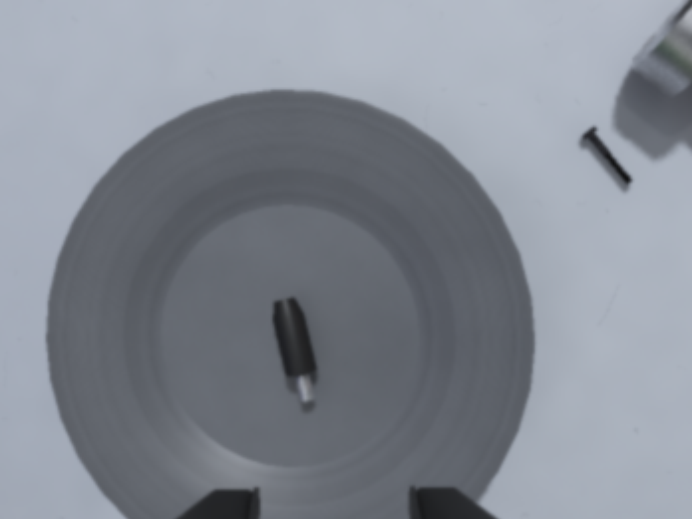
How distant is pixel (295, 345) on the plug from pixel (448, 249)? 6.6 centimetres
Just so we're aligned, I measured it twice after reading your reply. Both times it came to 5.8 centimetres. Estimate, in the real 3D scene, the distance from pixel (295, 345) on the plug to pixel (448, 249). 5.8 centimetres
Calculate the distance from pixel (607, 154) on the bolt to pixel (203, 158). 13.1 centimetres
